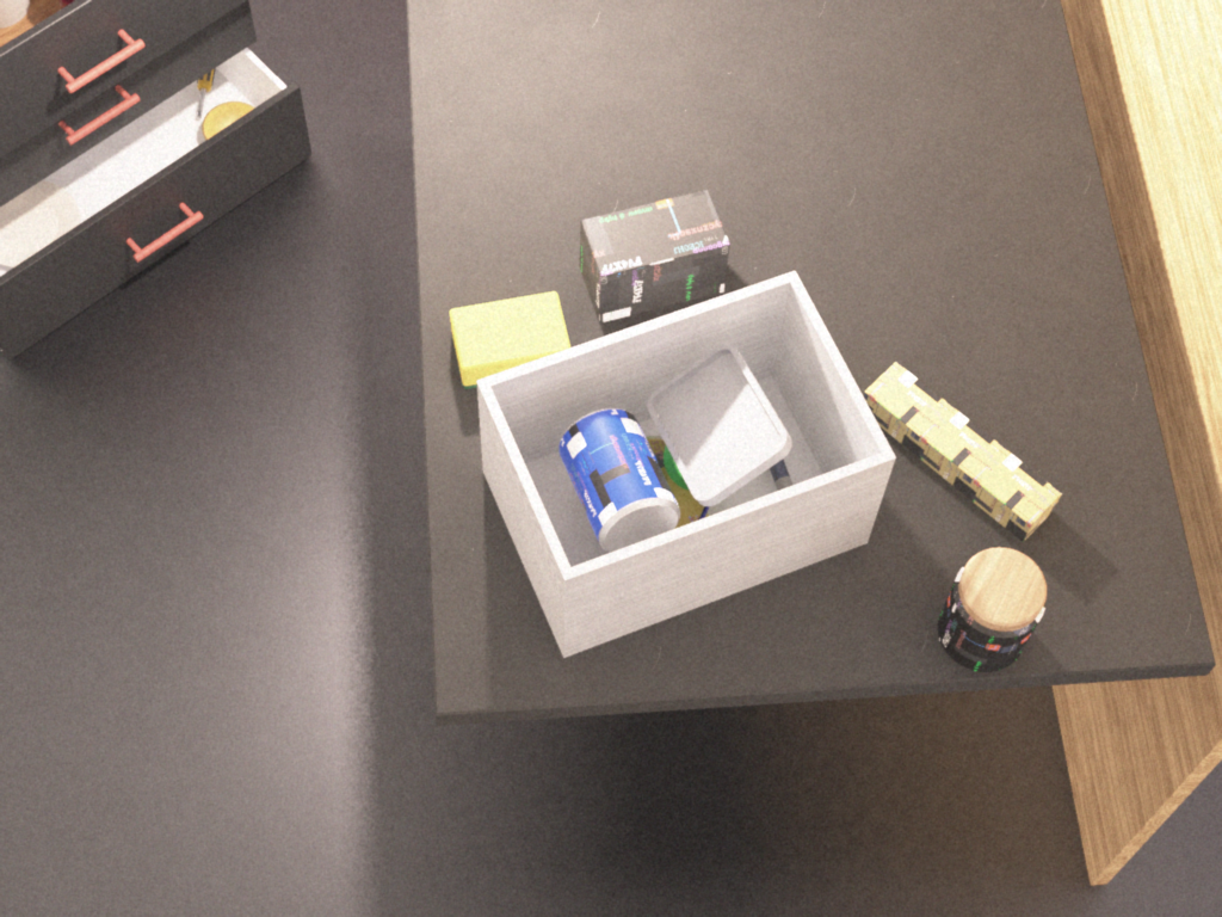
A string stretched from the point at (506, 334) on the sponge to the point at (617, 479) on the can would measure 0.26 m.
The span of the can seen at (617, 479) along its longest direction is 0.12 m.
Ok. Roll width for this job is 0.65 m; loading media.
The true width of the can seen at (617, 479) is 0.07 m.
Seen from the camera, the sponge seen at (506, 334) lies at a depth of 1.86 m.
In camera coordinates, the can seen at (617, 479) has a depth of 1.66 m.
